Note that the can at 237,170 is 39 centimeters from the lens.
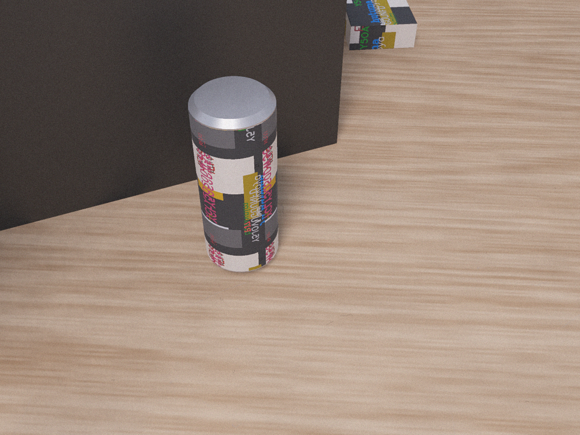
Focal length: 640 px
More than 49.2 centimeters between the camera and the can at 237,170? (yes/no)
No
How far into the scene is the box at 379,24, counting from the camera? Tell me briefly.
The box at 379,24 has a depth from the camera of 66.2 centimeters.
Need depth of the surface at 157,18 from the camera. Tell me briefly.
In camera coordinates, the surface at 157,18 has a depth of 42.6 centimeters.
